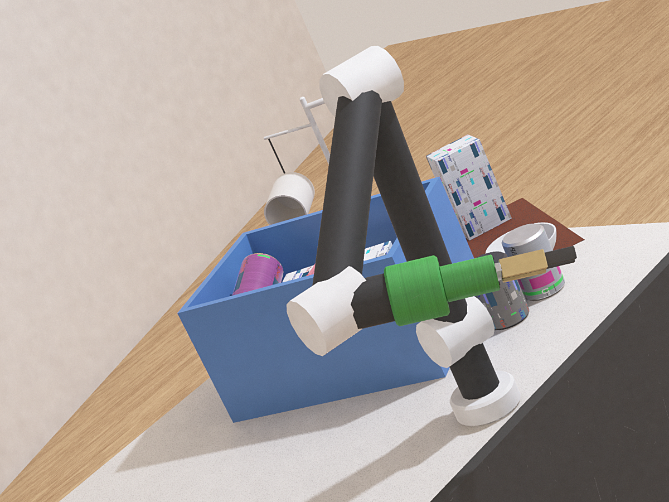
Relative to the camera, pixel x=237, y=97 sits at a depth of 671 cm.
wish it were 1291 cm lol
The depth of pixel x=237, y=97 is 671 cm.
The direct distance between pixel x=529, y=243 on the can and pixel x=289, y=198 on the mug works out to 62 cm.
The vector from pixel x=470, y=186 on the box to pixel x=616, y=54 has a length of 412 cm.
